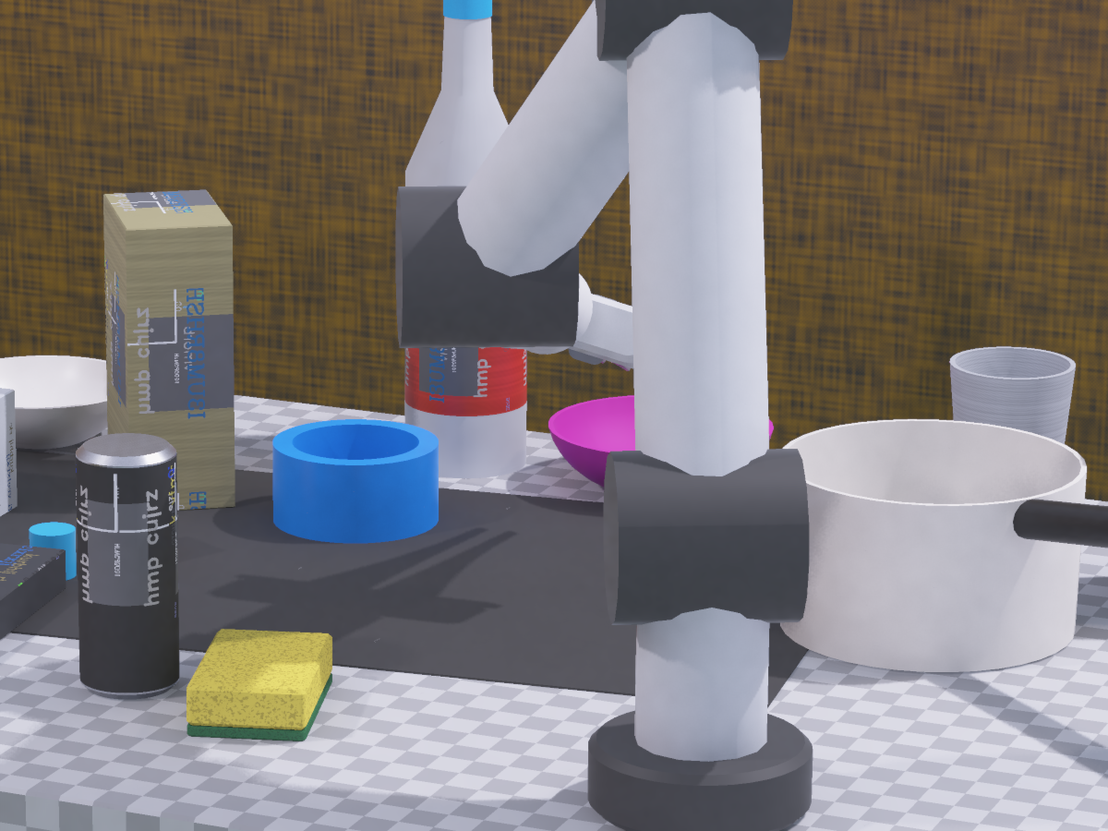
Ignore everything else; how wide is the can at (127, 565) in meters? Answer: In reality, the can at (127, 565) is 0.05 meters wide.
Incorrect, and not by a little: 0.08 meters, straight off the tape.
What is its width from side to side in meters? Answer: The physical width of the can at (127, 565) comes out to 0.08 meters.
